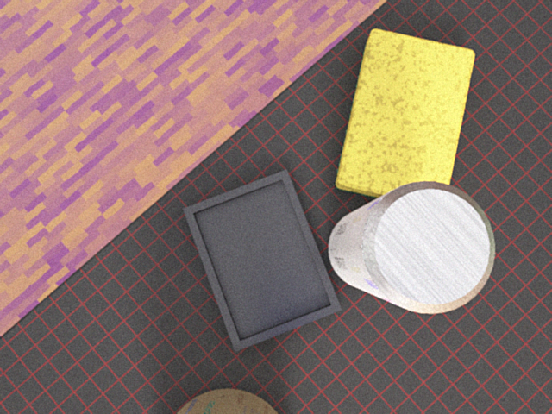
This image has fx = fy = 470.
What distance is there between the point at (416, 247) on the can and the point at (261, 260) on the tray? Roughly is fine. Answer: 15 cm
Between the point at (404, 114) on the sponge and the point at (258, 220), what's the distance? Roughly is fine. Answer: 12 cm
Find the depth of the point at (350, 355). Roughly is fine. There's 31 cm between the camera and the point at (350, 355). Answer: 31 cm
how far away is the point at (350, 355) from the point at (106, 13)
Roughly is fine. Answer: 116 cm
